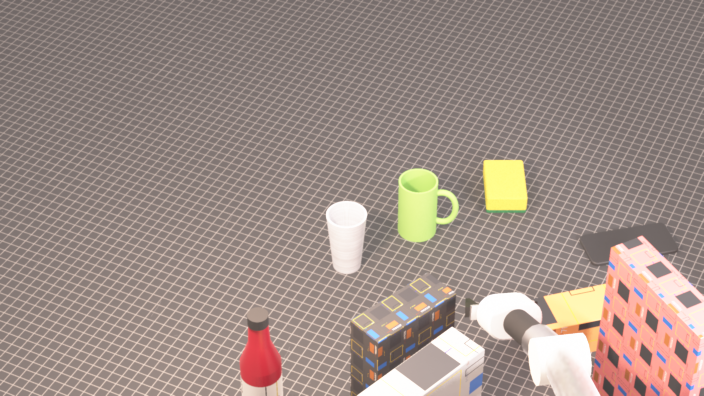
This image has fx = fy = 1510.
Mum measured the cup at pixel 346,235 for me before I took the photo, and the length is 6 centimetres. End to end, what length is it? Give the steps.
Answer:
Physical span = 6.0 cm (your figure)
So the length is 6.0 cm.
